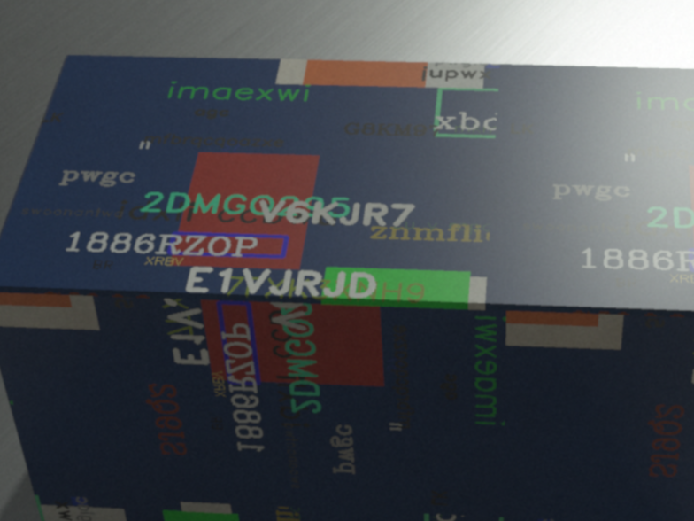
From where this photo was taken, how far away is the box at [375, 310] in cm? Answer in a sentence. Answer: The camera depth at the box at [375, 310] is 28.1 cm.
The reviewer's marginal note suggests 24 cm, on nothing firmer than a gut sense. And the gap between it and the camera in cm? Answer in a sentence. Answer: Along the camera's viewing axis, the box at [375, 310] is 28.1 cm out.
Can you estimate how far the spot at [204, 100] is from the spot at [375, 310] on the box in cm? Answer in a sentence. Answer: From the spot at [375, 310] on the box to the spot at [204, 100] it is 6.4 cm.
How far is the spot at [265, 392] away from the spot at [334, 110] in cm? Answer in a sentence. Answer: Measured point to point, the spot at [265, 392] and the spot at [334, 110] are 5.5 cm apart.
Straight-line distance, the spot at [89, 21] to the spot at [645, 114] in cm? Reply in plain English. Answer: Straight-line distance, the spot at [89, 21] to the spot at [645, 114]: 20.7 cm.
